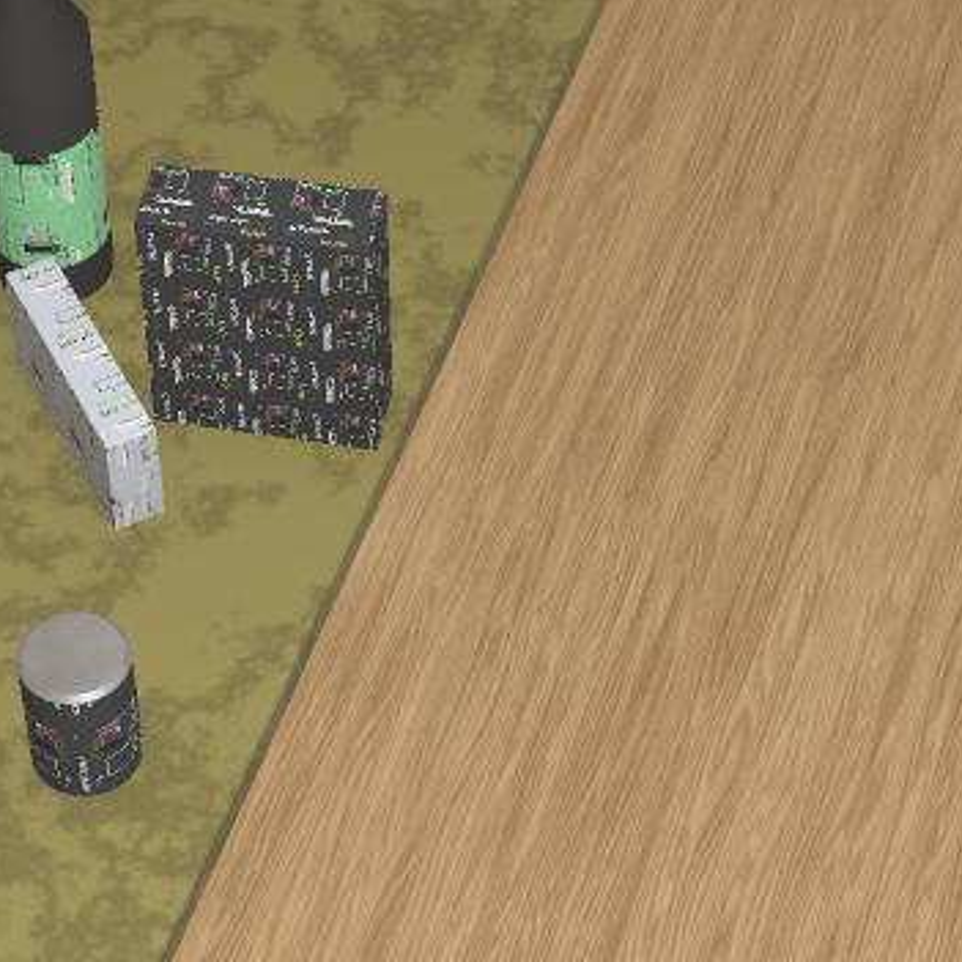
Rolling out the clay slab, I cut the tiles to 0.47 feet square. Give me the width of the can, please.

Approx. 0.2 feet.

